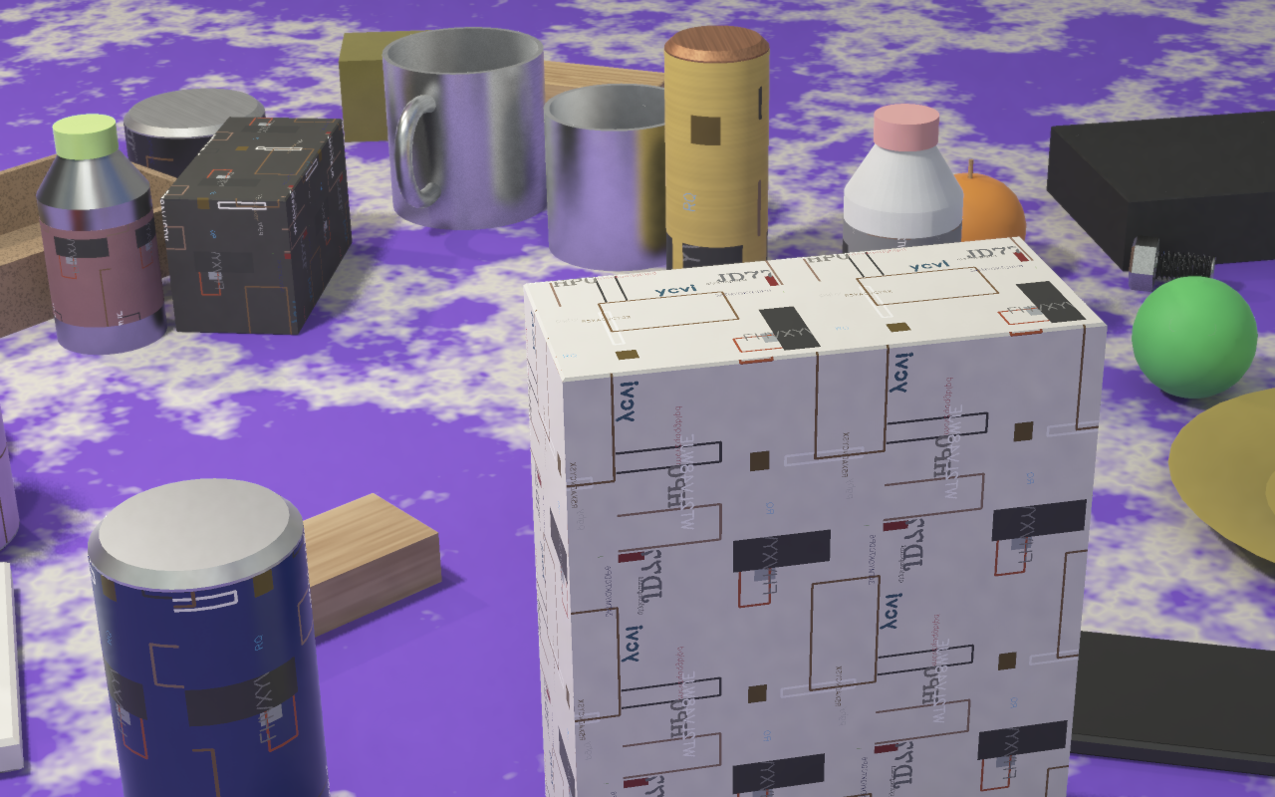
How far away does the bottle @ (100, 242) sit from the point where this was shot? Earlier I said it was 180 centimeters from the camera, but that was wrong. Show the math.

True size ≈ 5.4 cm
Endpoints: (43, 241), (154, 226)
Apparent size = √((154 − 43)² + (241 − 226)²) = 112 px
Focal length ≈ 2140 px
Distance = focal length × true size / apparent size = 2140 × 5.4 / 112 = 103.2 cm
